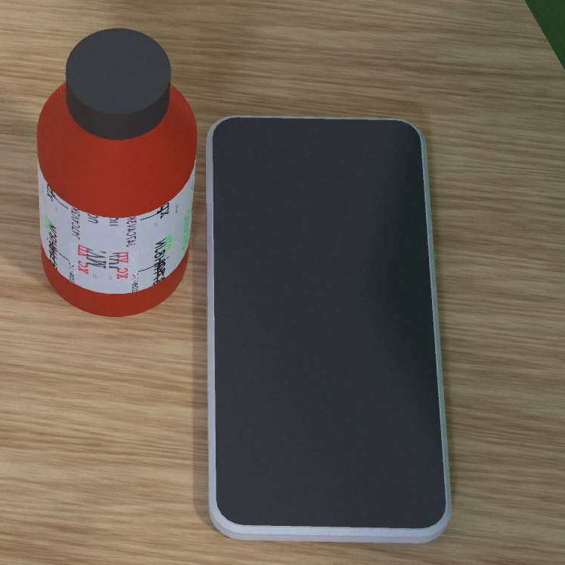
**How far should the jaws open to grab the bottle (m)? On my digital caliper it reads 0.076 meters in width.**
0.076 meters.

